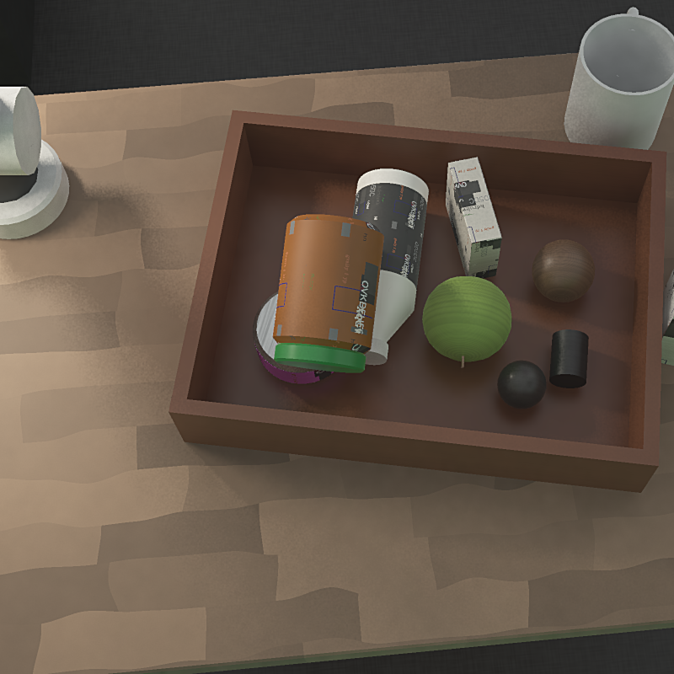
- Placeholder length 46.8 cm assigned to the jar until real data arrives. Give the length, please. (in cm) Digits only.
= 12.4
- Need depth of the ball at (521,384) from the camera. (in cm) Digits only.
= 98.5
